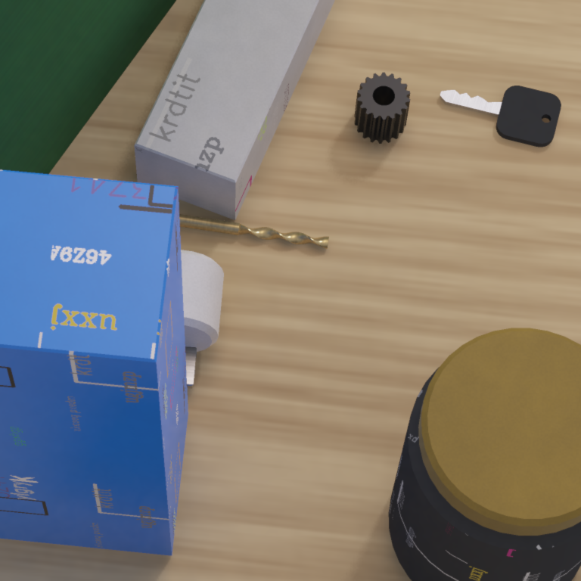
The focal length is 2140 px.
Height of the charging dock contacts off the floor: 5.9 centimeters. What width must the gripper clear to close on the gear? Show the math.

Depth ≈ 89.4 cm
Edge pixels: (357, 103), (407, 112)
Size in pixels = √((407 - 357)² + (112 - 103)²) = 51 px
Real size = depth × size in pixels / focal length = 89.4 × 51 / 2140 = 2.1 cm
